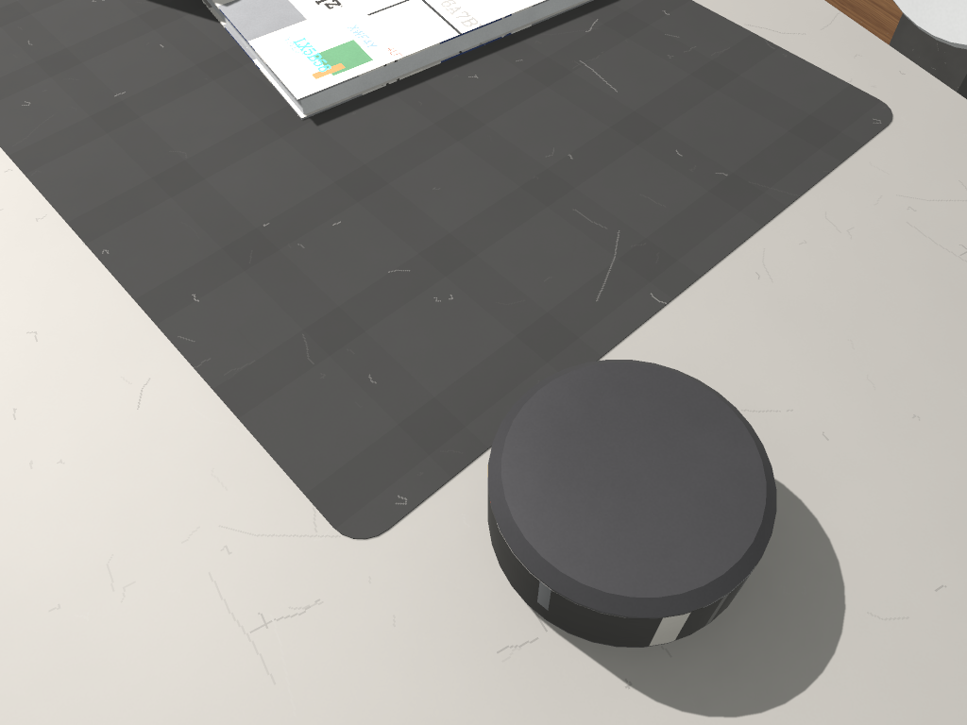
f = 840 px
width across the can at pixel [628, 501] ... 0.083 m.
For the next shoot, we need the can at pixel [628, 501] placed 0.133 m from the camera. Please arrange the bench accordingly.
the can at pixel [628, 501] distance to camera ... 0.241 m.
